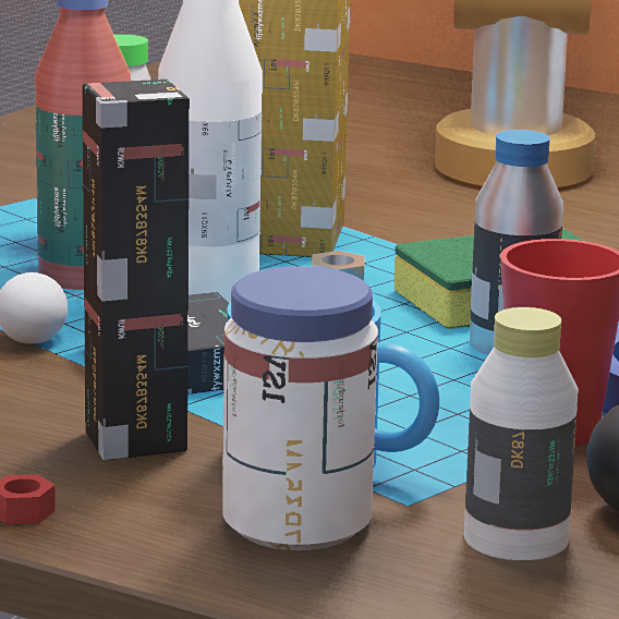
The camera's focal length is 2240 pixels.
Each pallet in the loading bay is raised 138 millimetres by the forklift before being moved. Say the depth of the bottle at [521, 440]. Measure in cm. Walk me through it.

Actual span: about 11.5 cm
Edge pixels: (515, 559), (528, 307)
Apparent span = sqrt((528 - 515)^2 + (559 - 307)^2) = 252 px
Depth = focal length * actual span / apparent span = 2240 * 11.5 / 252 = 102.2 cm
